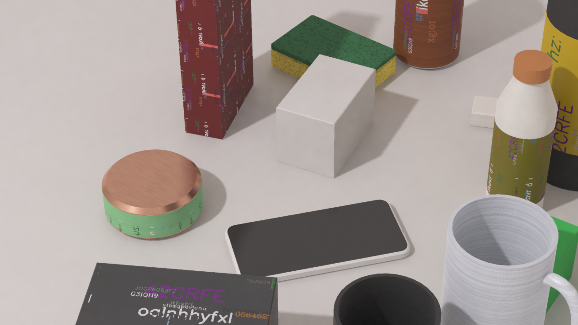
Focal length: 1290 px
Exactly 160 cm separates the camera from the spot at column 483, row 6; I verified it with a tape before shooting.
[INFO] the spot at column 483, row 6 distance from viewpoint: 160 cm.
